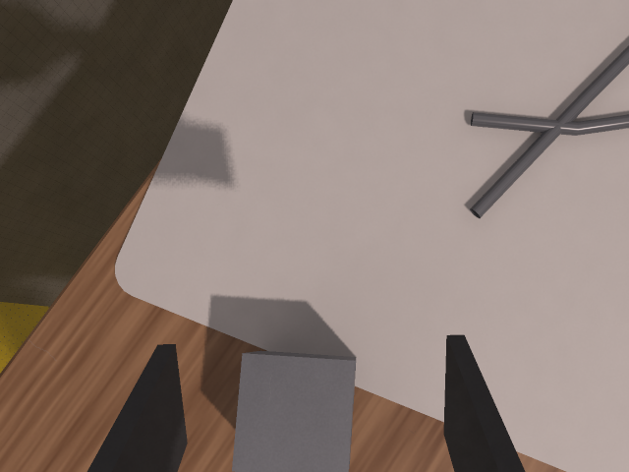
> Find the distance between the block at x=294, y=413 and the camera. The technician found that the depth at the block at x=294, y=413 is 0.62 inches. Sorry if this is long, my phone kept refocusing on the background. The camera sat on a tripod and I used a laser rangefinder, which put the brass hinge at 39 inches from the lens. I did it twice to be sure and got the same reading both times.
Roughly 8.1 inches. The 0.62 inches figure must have the wrong number or unit.
